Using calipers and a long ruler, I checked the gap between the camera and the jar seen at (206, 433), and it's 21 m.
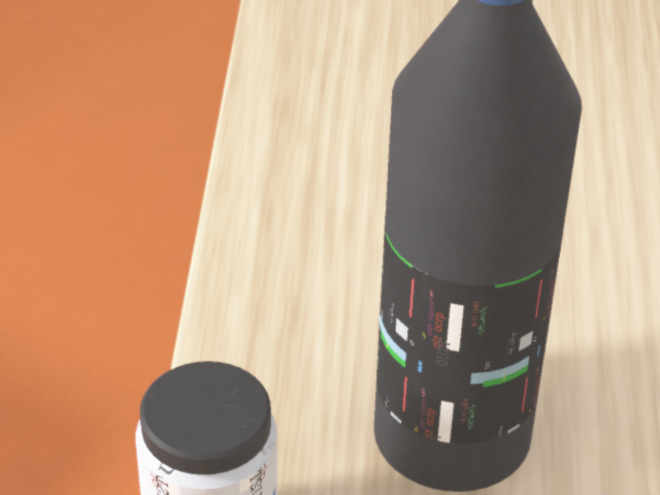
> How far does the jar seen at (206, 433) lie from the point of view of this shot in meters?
About 0.785 m, going by the photo. Is 21 m a typo?
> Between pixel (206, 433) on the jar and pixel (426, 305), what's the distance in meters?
roughly 0.124 m
